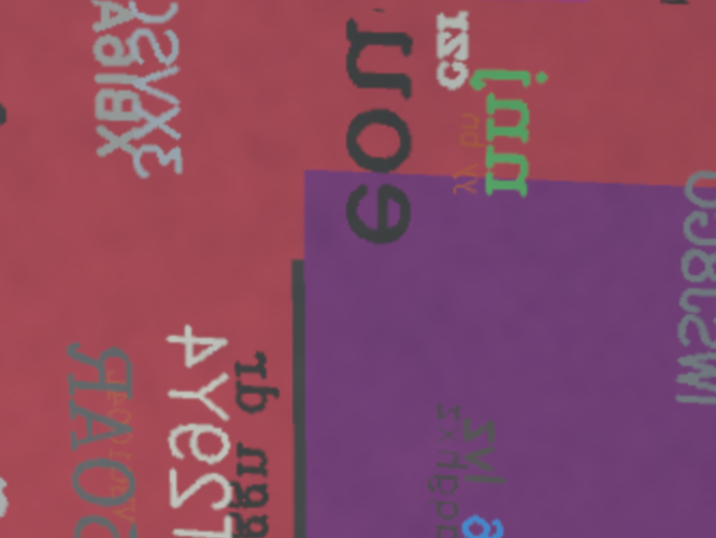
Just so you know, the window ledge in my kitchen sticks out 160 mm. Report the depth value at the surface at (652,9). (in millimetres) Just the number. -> 281
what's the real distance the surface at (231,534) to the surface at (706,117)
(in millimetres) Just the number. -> 84
